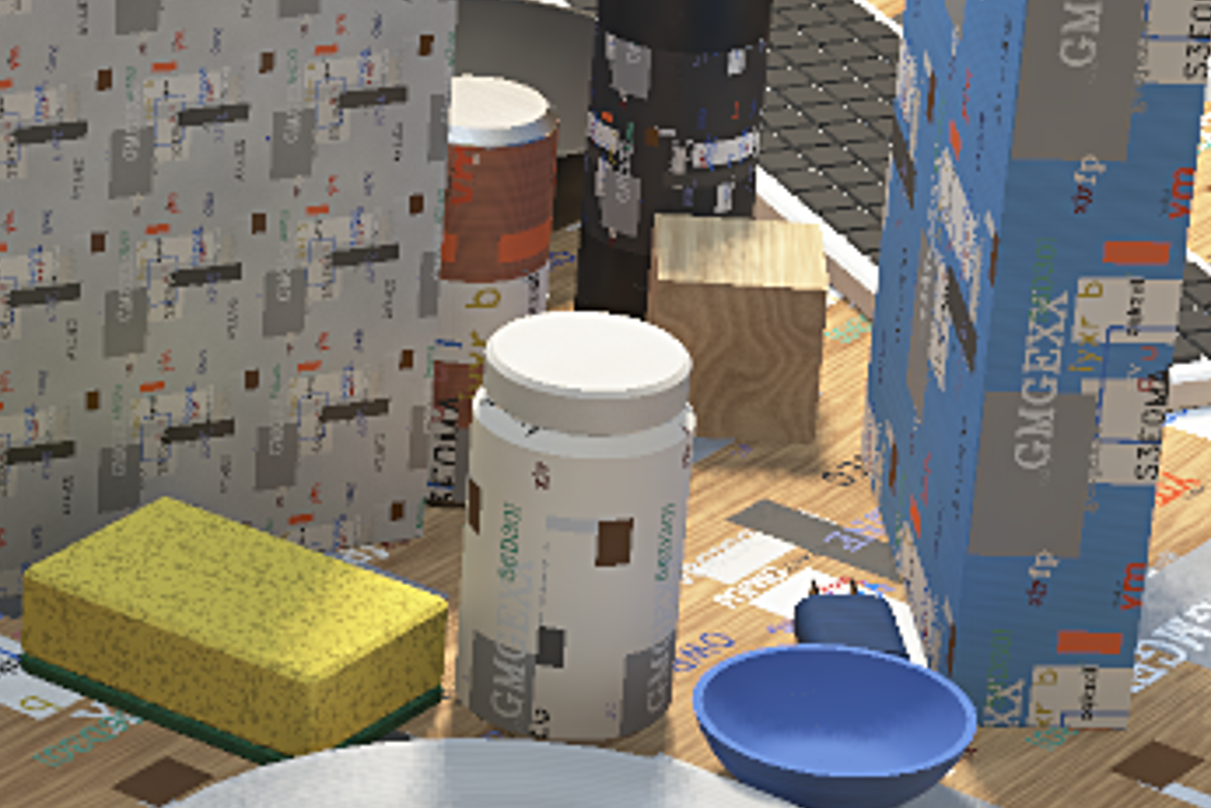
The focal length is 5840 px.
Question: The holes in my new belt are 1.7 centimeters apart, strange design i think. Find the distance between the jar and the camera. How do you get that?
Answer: True span ≈ 6.5 cm
Opposite edges: (467, 518), (683, 537)
Span in pixels = √((683 − 467)² + (537 − 518)²) = 217 px
Distance from the camera = focal length × true span / span in pixels = 5840 × 6.5 / 217 = 174.9 cm
